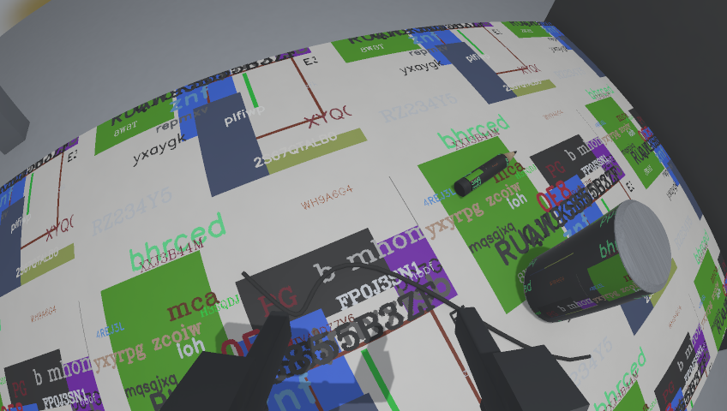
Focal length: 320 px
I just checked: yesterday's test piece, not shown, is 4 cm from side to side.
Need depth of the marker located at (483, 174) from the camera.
about 28.2 cm
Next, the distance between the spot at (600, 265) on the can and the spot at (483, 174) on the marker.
about 14.6 cm
